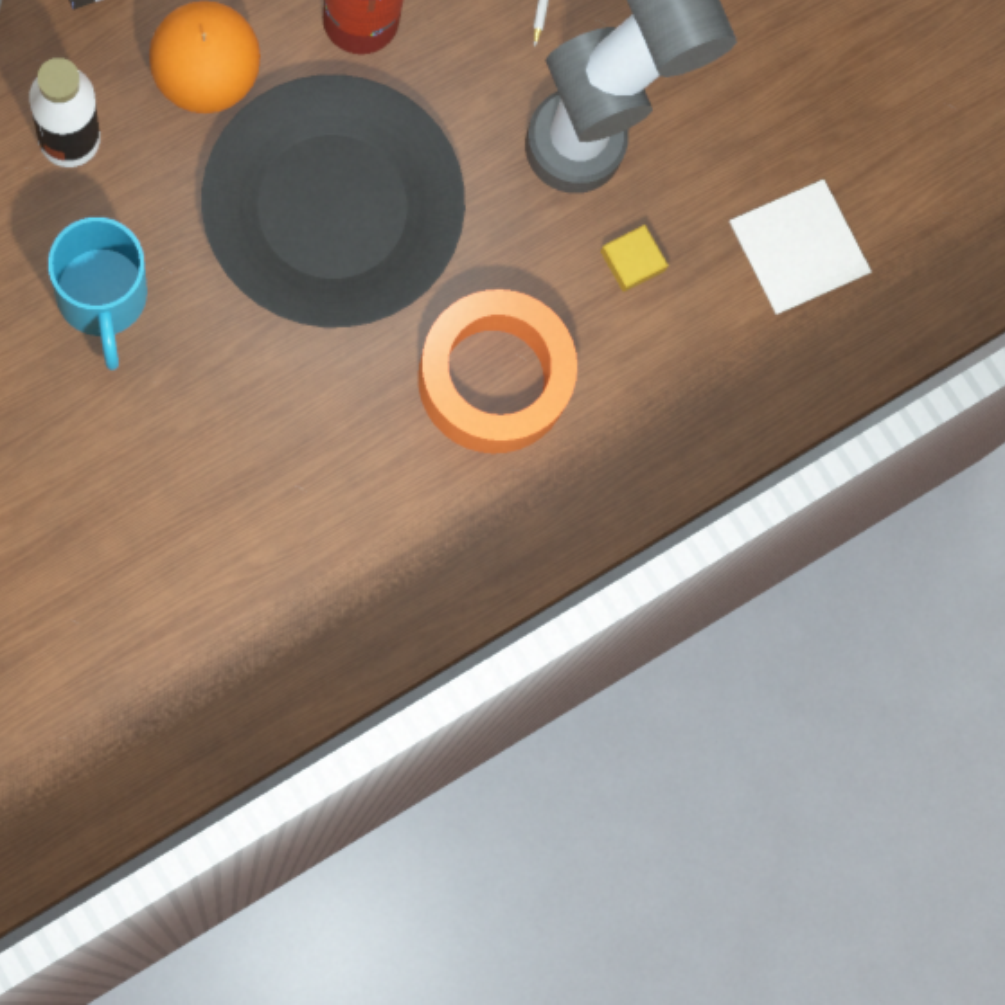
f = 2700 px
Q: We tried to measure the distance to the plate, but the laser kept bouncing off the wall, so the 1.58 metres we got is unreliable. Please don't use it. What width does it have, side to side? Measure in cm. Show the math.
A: Distance ~ 203.6 cm
Edges: (202, 200), (464, 200)
Size in the image = 464 - 202 = 262 px
Actual size = distance * size in the image / focal length = 203.6 * 262 / 2700 = 19.8 cm
